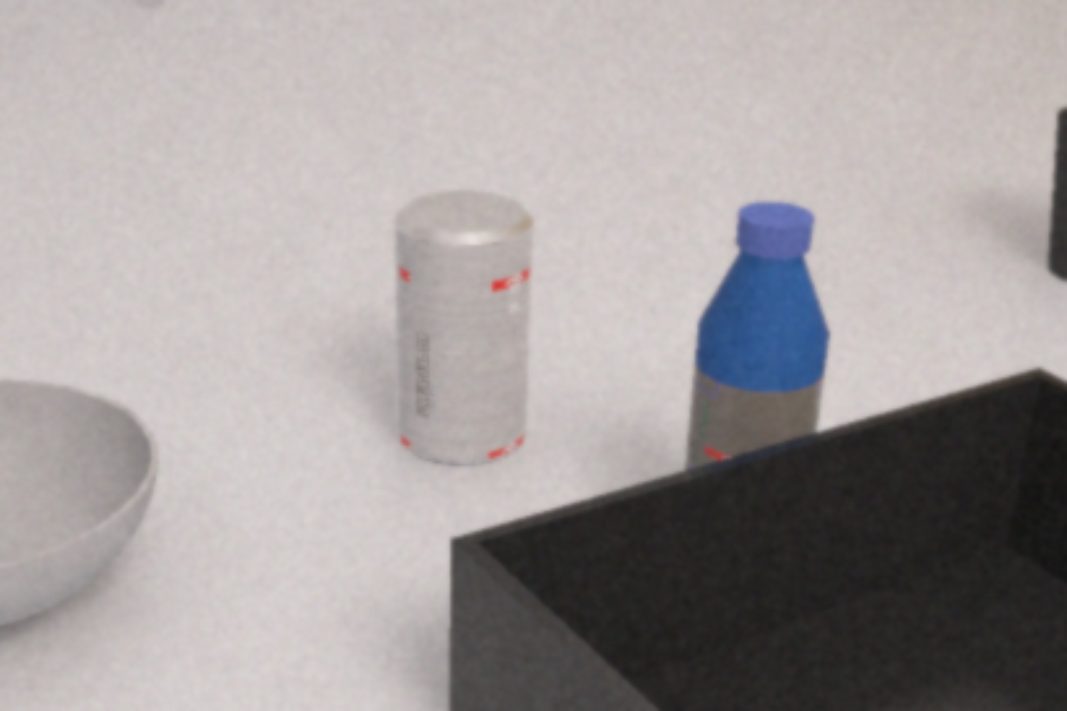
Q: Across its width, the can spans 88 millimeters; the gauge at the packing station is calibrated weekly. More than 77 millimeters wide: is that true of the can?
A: yes
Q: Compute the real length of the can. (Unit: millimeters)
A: approx. 183 millimeters
